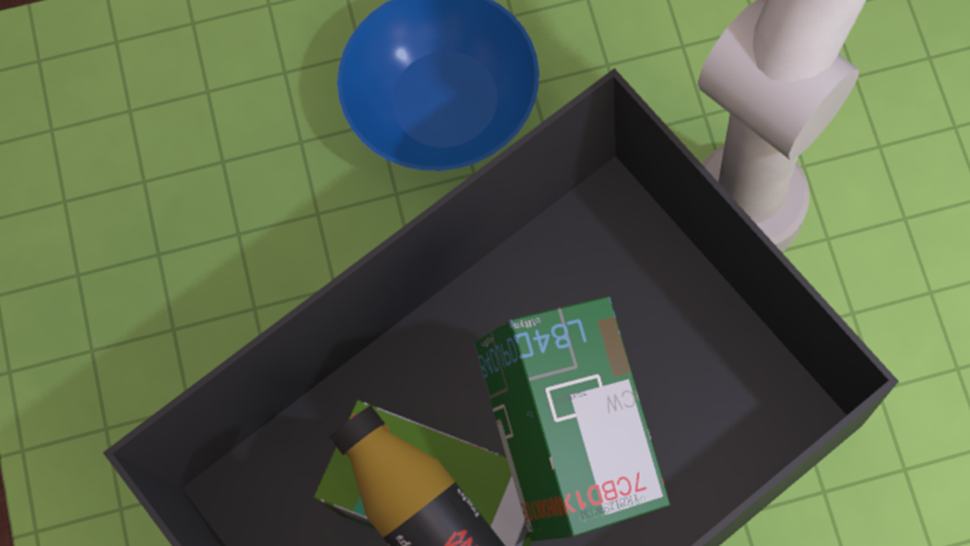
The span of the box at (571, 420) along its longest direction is 12.3cm.
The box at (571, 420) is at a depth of 70.3cm.
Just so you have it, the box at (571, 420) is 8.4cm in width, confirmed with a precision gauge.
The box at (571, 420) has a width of 8.4cm.
